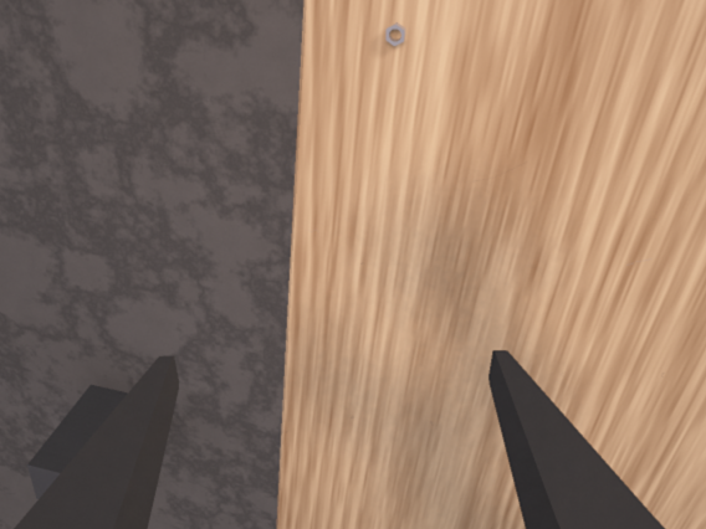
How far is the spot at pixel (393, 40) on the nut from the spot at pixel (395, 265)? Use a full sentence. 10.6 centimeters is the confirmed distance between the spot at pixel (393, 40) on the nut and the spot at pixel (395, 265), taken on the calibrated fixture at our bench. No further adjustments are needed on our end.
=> The distance from the spot at pixel (393, 40) on the nut to the spot at pixel (395, 265) is 10.6 centimeters.
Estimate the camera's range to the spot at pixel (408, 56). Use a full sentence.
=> The spot at pixel (408, 56) is at a depth of 26 centimeters.
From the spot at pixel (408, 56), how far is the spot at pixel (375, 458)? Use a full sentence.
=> Measured in 3D, the distance from the spot at pixel (408, 56) to the spot at pixel (375, 458) is 23.8 centimeters.
